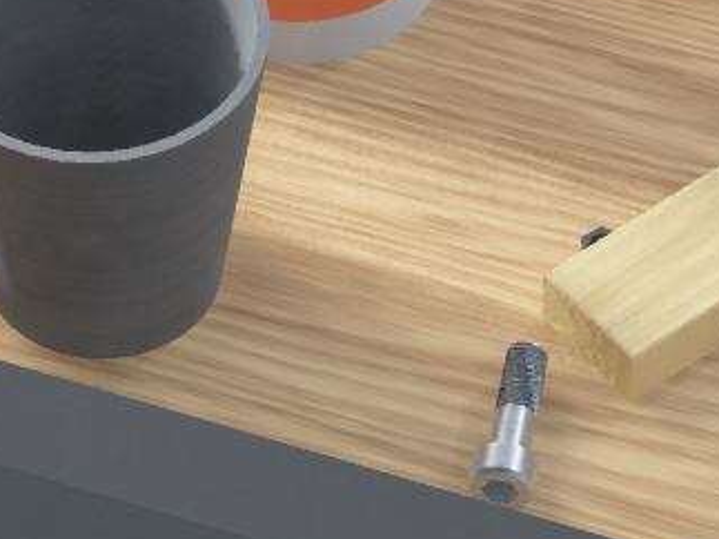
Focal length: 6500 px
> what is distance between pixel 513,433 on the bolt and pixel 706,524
about 0.05 m
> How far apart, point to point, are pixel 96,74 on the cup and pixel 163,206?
about 0.07 m
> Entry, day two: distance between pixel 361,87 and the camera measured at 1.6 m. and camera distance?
1.6 m
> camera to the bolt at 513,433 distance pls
about 1.51 m
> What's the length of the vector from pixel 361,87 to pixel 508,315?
about 0.08 m
